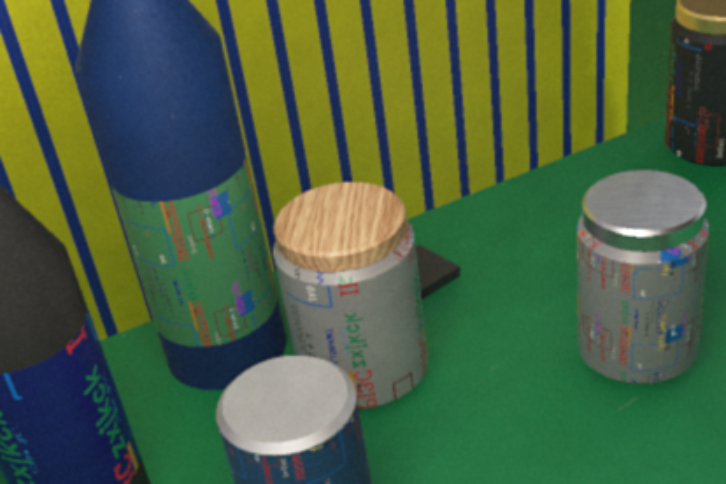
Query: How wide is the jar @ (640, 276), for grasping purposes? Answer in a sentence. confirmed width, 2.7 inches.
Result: That's given as 2.7 inches.
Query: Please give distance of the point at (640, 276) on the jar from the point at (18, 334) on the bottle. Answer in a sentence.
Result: It comes to 12.7 inches.
